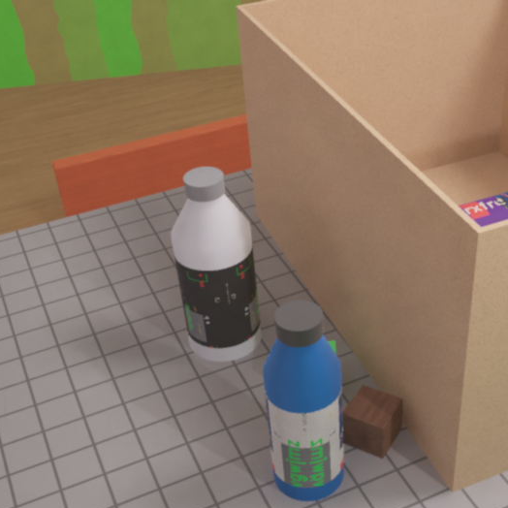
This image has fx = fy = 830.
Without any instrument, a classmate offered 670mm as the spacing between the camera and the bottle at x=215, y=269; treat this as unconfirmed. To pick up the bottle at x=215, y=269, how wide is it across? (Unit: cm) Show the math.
Distance ≈ 65.5 cm
Edge pixels: (176, 270), (253, 257)
Apparent size = √((253 - 176)² + (270 - 257)²) = 78 px
True size = distance × apparent size / focal length = 65.5 × 78 / 830 = 6.2 cm
